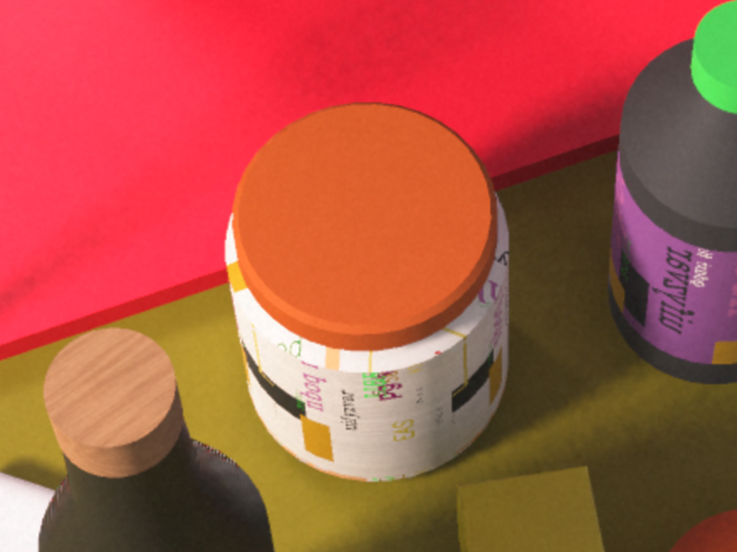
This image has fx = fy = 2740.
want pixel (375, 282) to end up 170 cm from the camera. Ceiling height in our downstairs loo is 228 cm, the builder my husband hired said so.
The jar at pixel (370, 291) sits 78 cm from the camera.
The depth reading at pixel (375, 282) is 78 cm.
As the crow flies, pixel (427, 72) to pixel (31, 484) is 20 cm.
